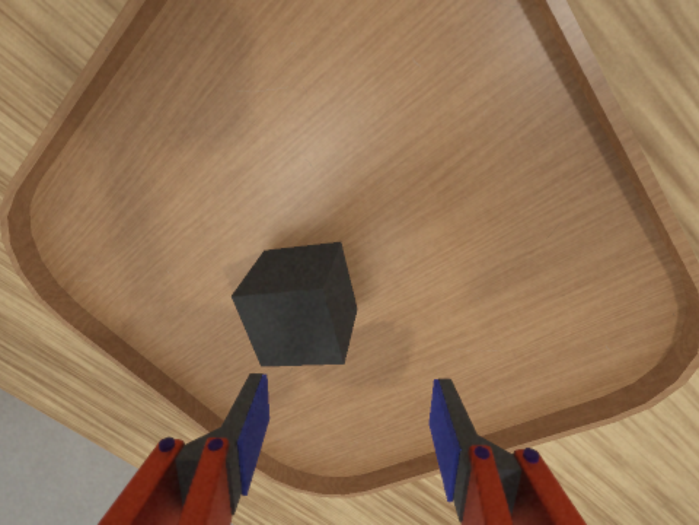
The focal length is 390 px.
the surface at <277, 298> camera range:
0.171 m.
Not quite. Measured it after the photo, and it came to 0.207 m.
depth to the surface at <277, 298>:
0.207 m.
